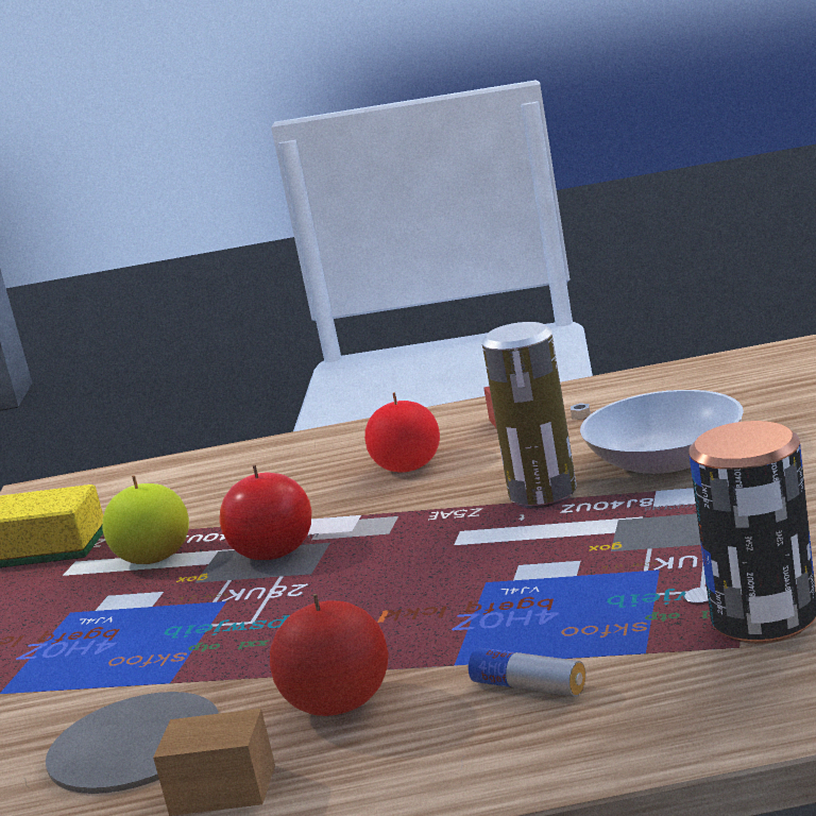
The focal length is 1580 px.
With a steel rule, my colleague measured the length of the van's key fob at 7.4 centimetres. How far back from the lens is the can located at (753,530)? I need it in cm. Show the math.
True size ~ 13.3 cm
Edges: (741, 422), (766, 642)
Apparent size = sqrt((766 - 741)**2 + (642 - 422)**2) = 221 px
Depth = focal length * true size / apparent size = 1580 * 13.3 / 221 = 95.1 cm
